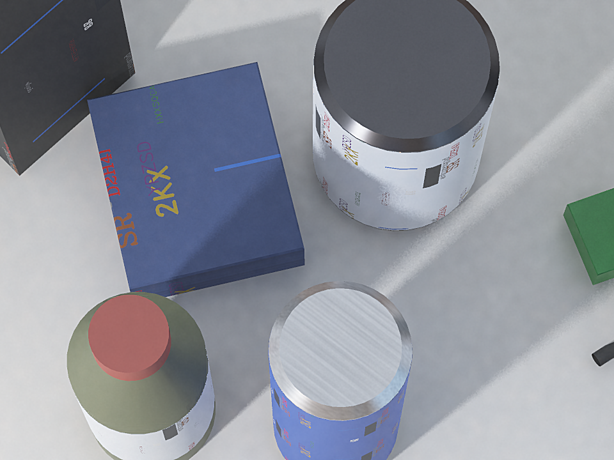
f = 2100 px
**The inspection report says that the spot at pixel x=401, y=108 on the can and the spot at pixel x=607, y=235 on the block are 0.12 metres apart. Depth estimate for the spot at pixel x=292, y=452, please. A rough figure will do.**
0.76 metres

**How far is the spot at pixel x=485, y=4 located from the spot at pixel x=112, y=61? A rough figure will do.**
0.16 metres

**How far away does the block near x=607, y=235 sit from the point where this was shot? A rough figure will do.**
0.81 metres

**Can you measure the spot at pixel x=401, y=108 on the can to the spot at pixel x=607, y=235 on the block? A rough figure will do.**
0.12 metres

